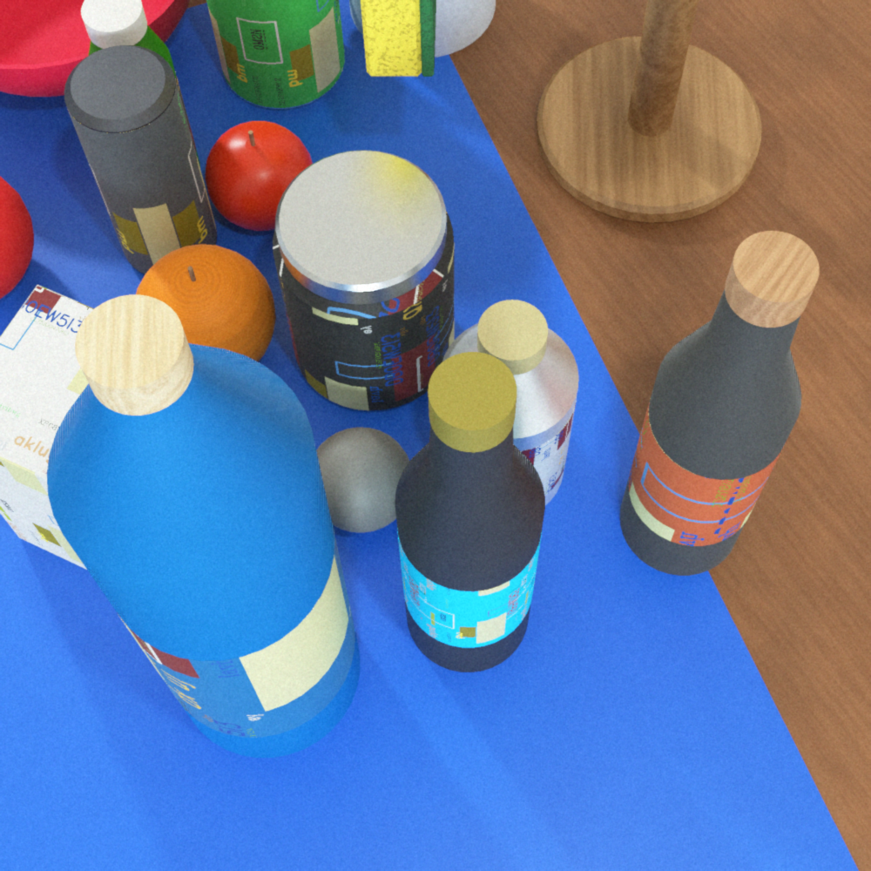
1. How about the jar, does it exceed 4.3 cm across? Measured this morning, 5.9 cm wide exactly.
yep
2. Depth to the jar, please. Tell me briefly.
43.7 cm.
